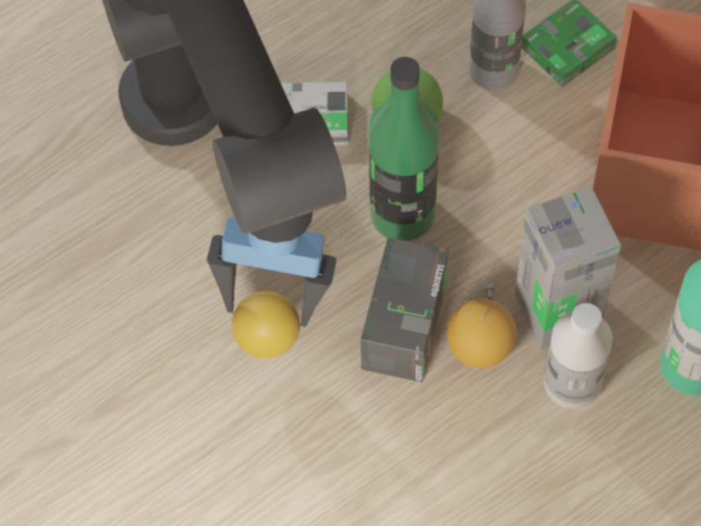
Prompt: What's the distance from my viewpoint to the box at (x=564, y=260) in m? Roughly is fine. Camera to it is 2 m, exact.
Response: 2

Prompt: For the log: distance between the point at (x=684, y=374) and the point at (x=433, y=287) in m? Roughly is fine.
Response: 0.3

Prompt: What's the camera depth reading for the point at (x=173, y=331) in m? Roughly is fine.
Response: 2.2

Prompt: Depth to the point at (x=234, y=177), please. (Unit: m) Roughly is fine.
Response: 1.8

